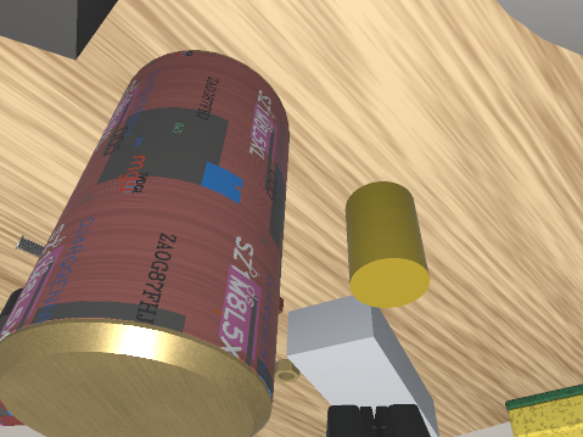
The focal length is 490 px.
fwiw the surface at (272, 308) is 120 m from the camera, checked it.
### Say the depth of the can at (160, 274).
102 mm

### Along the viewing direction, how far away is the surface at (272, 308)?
That 120 m doesn't fit this picture. I'd estimate 123 mm.

